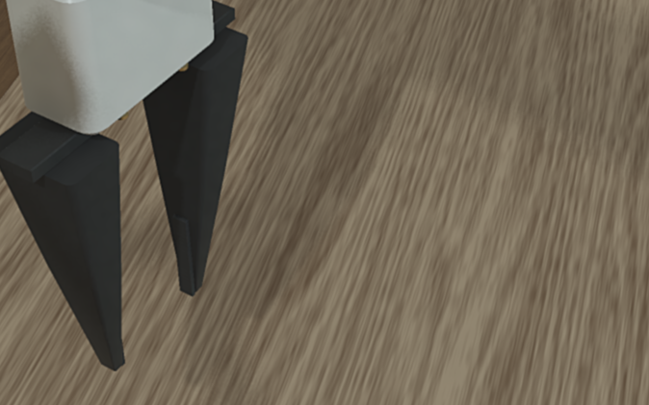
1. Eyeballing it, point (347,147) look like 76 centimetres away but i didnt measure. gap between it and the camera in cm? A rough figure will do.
86
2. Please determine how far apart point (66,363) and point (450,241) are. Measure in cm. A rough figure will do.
22
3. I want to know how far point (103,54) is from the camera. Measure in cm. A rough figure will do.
47
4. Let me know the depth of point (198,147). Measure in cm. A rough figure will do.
55
